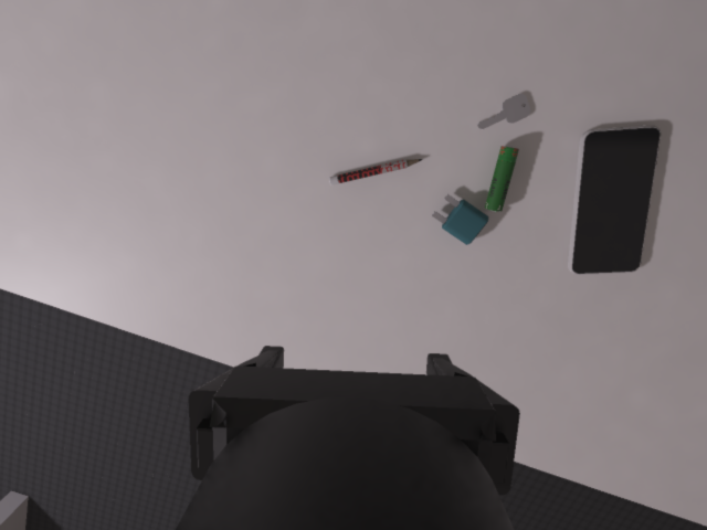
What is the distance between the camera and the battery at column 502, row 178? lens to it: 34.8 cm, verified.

34.8 cm

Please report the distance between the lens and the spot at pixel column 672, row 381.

about 41.2 cm

